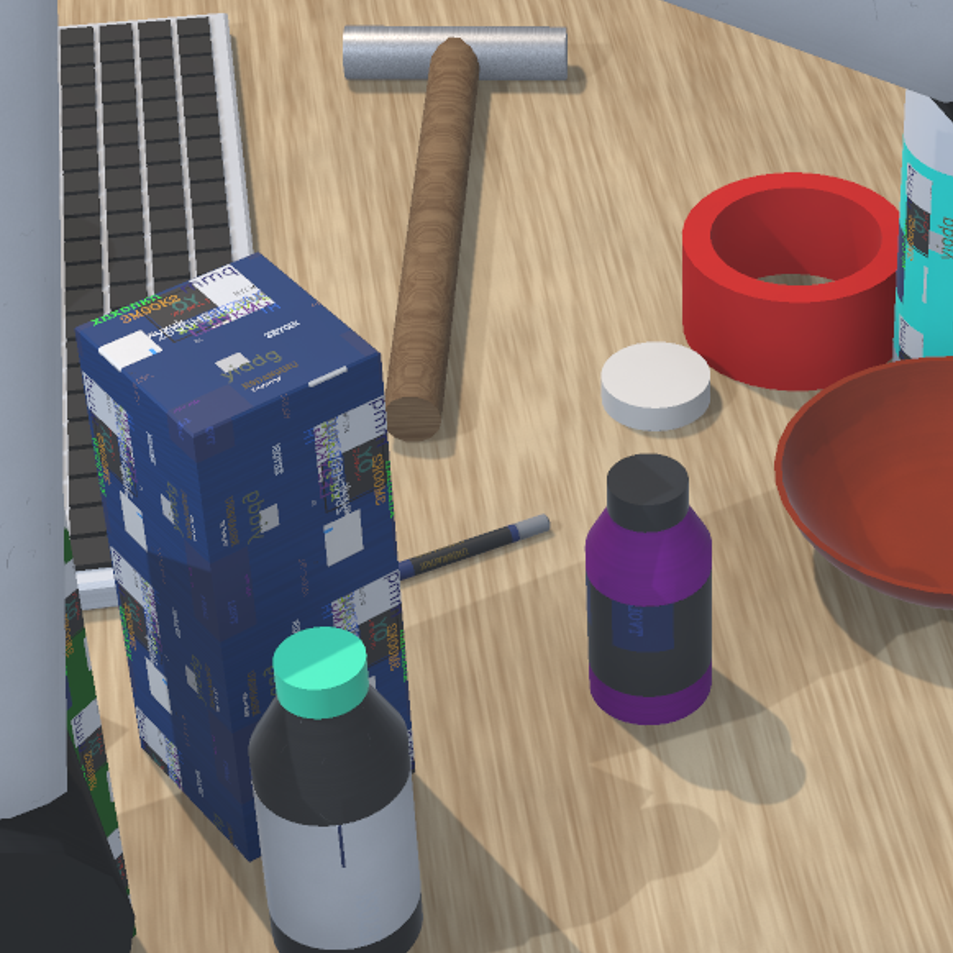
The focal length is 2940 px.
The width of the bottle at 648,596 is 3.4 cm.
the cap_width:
3.4 cm
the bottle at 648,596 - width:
3.4 cm
